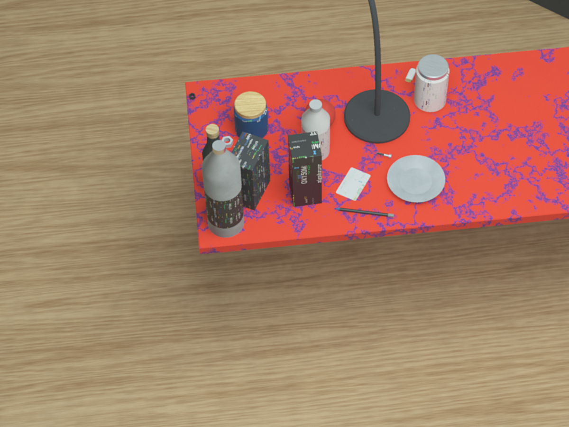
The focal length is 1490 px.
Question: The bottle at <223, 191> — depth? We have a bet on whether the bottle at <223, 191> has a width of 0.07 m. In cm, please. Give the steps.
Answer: Actual span ≈ 8.5 cm
Endpoints: (204, 190), (241, 186)
Span in the image = √((241 - 204)² + (190 - 186)²) = 37 px
Depth = focal length · actual span / span in the image = 1490 · 8.5 / 37 = 342.3 cm
